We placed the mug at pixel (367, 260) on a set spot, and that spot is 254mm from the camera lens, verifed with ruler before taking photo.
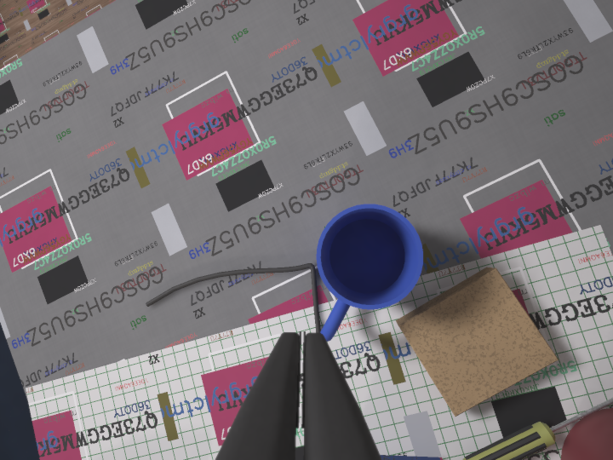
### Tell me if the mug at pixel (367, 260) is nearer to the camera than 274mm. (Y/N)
Y

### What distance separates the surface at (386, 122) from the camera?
262mm

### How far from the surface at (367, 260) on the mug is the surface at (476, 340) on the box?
83mm

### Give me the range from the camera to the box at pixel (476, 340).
225mm

